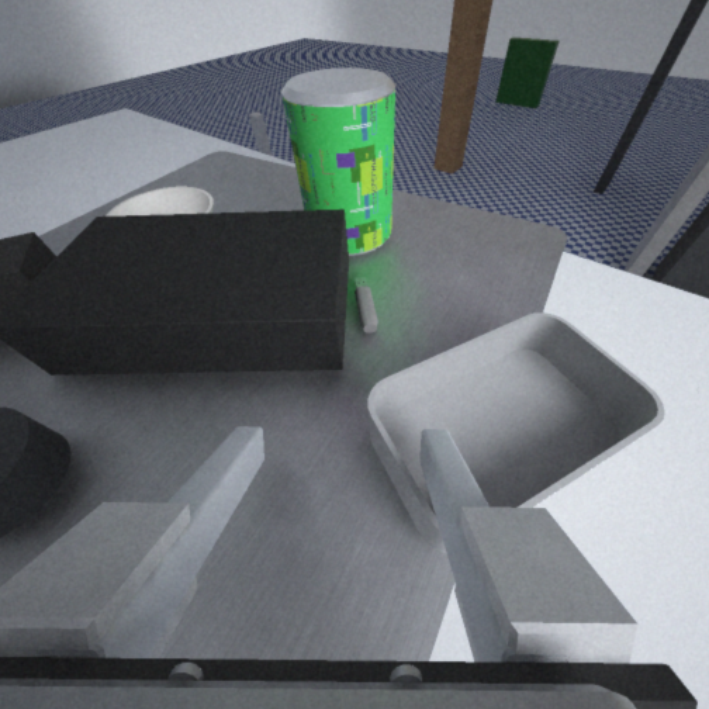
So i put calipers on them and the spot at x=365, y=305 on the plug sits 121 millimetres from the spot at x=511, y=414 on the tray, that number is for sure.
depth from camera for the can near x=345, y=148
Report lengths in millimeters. about 221 millimetres
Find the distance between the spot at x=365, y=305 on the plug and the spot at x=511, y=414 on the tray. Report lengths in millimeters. 121 millimetres
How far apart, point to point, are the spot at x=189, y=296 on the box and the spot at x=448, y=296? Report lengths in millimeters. about 184 millimetres
